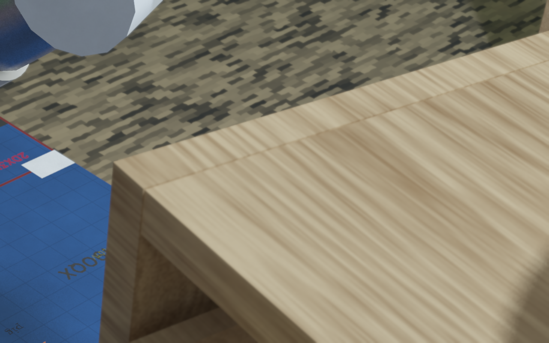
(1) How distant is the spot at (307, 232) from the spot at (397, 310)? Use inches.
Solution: Roughly 1.3 in
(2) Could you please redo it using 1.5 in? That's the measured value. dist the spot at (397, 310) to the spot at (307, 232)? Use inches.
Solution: 1.5 in
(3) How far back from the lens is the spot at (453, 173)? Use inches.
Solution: Roughly 17.1 in
